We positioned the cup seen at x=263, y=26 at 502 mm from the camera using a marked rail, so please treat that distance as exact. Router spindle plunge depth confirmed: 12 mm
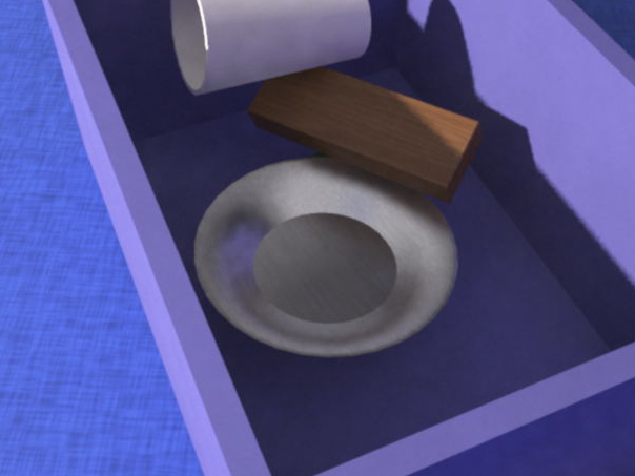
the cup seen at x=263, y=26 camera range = 502 mm
